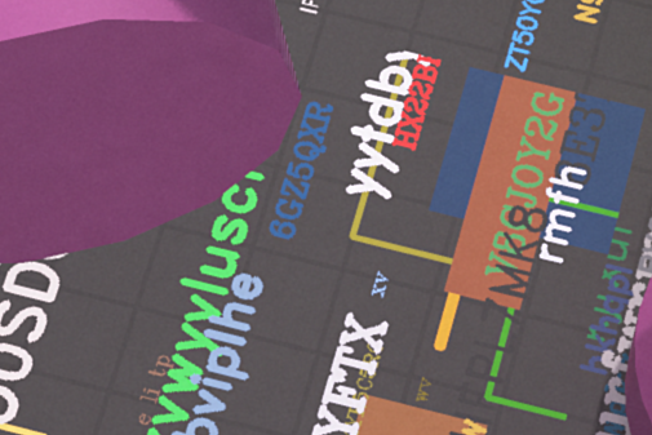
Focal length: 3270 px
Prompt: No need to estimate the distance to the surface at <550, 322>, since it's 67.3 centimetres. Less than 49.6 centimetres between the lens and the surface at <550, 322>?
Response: No.

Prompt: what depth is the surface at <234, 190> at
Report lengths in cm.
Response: 68.6

